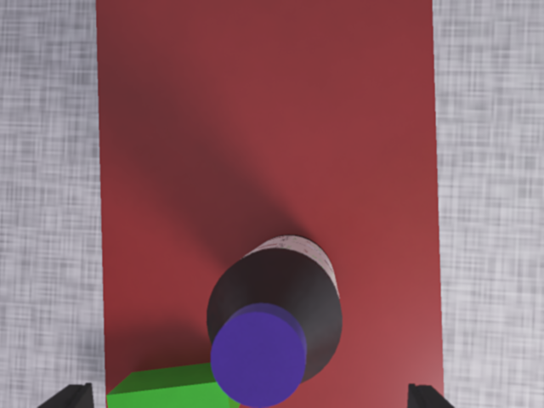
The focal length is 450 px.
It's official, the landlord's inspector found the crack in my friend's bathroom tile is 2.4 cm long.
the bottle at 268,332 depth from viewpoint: 14 cm
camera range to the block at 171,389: 27.2 cm
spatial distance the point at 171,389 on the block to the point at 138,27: 24.1 cm
